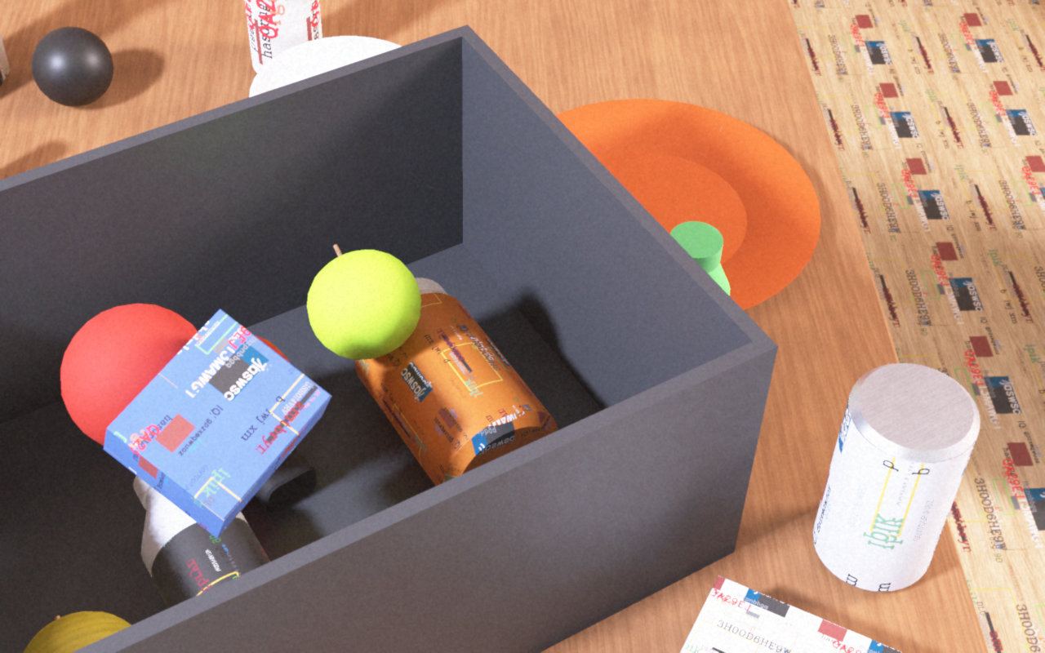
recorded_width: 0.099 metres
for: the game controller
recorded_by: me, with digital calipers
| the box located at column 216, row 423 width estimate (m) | 0.086 |
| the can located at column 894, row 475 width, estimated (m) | 0.064 |
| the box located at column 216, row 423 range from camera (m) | 0.728 |
